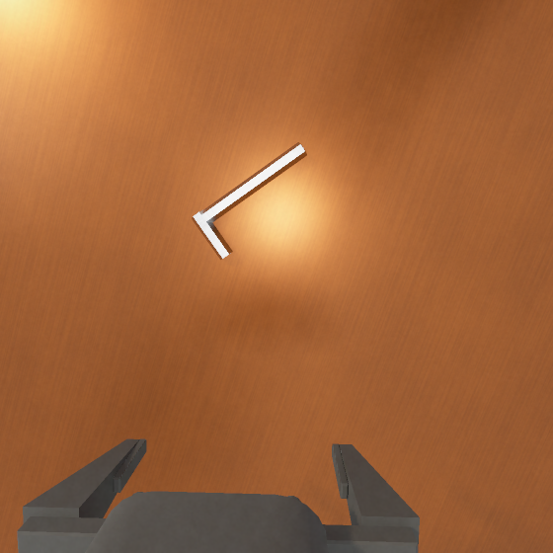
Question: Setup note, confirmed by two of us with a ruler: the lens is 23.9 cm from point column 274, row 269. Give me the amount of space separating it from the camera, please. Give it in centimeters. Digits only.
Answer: 23.9

